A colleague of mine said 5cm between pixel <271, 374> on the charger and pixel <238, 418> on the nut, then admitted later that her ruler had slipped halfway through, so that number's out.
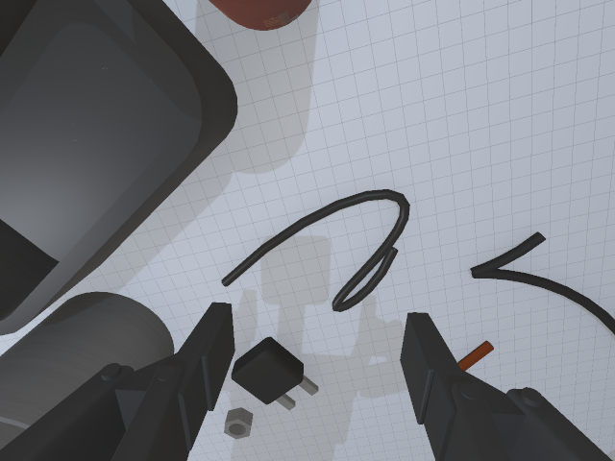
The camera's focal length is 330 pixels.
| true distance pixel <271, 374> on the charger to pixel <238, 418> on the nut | 6cm |
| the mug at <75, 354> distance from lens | 16cm |
